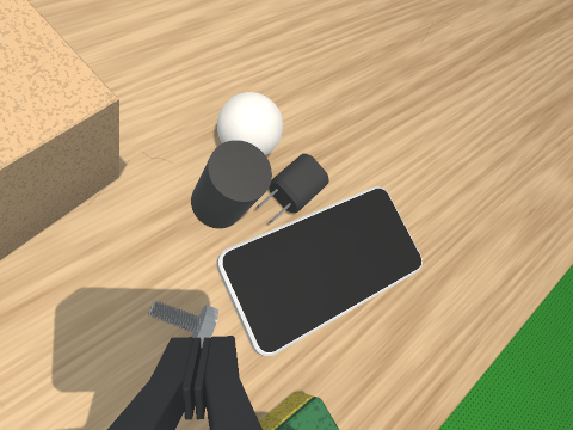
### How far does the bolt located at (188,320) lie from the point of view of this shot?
210 mm.

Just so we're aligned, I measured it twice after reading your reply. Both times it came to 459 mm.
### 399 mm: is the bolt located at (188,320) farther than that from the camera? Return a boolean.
True

